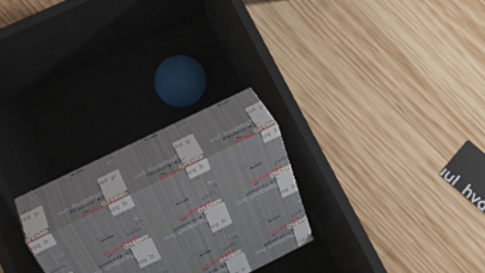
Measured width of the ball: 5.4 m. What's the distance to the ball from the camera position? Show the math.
5.4 m can't be right, so I'll go by the picture.
Real size ≈ 5.4 cm
Edge pixels: (155, 81), (205, 81)
Size in the image = 205 - 155 = 50 px
Focal length ≈ 860 px
Depth = focal length * real size / size in the image = 860 * 5.4 / 50 = 92.9 cm
